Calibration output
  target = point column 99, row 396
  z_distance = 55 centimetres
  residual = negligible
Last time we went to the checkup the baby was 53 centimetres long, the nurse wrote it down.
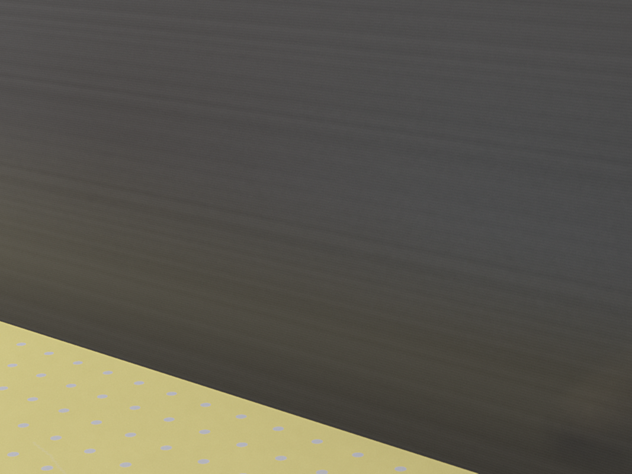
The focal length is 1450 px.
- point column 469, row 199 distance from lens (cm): 45
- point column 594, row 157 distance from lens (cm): 42
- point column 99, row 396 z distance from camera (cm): 55
